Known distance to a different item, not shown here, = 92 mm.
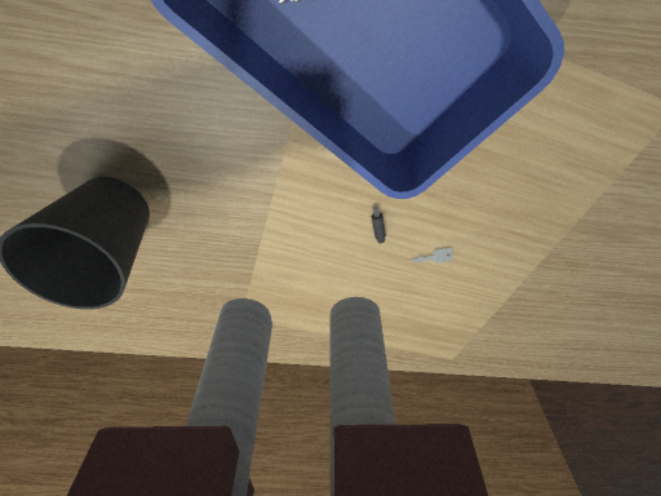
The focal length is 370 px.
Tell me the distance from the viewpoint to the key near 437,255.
Roughly 390 mm from the viewpoint.

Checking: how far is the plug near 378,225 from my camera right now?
357 mm from the camera.

